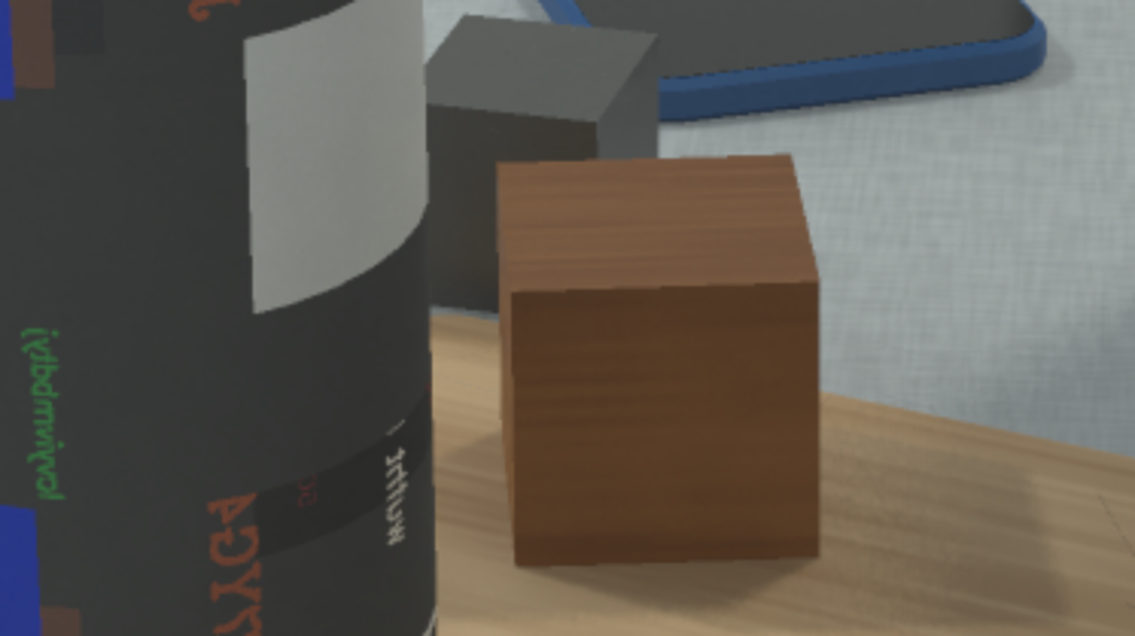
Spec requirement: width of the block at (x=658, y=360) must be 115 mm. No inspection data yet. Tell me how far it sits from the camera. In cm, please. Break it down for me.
True span ≈ 4.5 cm
Opposite edges: (500, 365), (819, 355)
Span in pixels = √((819 − 500)² + (365 − 355)²) = 319 px
Focal length ≈ 5630 px
Distance from the camera = focal length × true span / span in pixels = 5630 × 4.5 / 319 = 79.4 cm
